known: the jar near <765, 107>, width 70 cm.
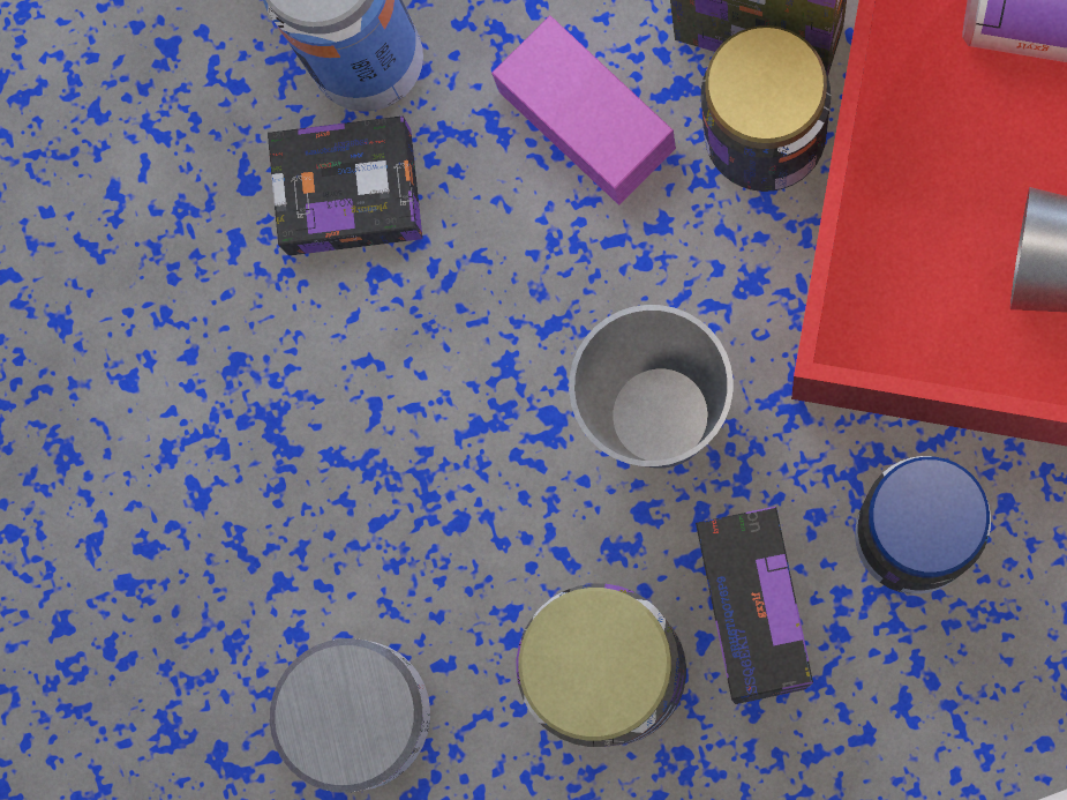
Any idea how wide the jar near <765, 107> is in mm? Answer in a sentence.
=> That 70 cm doesn't fit this picture. I'd estimate 70 mm.
